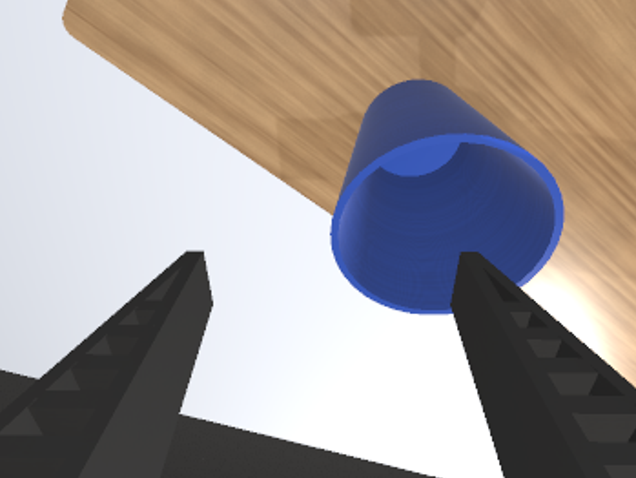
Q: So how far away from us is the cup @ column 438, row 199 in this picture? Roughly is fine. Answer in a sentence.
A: The cup @ column 438, row 199 sits 23cm from the camera.
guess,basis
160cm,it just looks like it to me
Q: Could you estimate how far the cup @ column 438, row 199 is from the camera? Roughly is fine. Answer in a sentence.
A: The cup @ column 438, row 199 sits 23cm from the camera.
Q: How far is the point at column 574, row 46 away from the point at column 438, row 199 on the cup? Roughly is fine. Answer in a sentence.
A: From the point at column 438, row 199 on the cup to the point at column 574, row 46 it is 10cm.
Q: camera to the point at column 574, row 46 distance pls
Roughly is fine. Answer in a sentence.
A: The point at column 574, row 46 has a depth from the camera of 20cm.
